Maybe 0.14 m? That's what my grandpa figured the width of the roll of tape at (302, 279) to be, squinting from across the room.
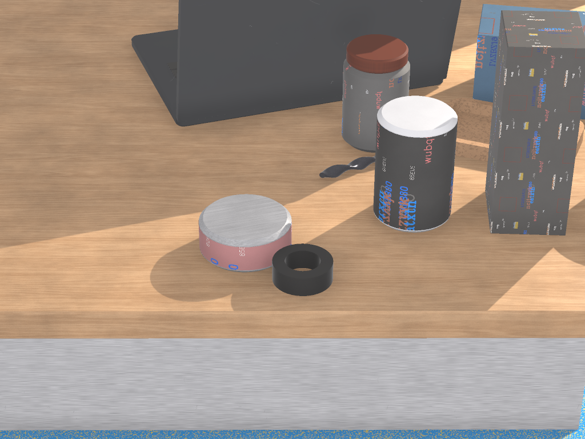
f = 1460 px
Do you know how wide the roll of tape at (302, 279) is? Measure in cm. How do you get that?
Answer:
Distance ≈ 128.9 cm
Opposite edges: (272, 269), (332, 269)
Span in pixels = 332 − 272 = 60 px
Actual span = distance × span in pixels / focal length = 128.9 × 60 / 1460 = 5.3 cm
